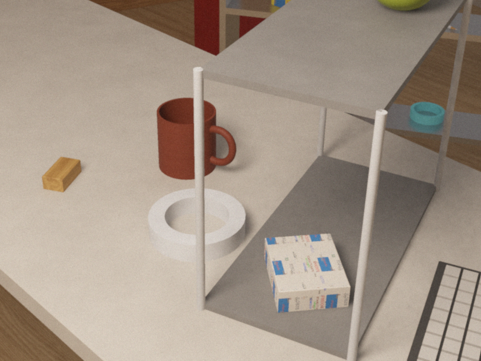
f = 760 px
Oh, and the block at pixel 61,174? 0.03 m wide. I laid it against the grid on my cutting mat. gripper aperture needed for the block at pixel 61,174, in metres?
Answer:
0.03 m
